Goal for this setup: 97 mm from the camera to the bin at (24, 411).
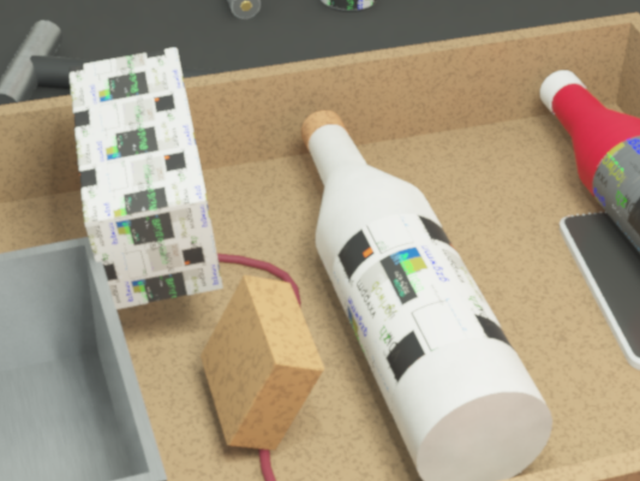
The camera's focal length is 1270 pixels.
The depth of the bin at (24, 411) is 732 mm.
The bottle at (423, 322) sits 692 mm from the camera.
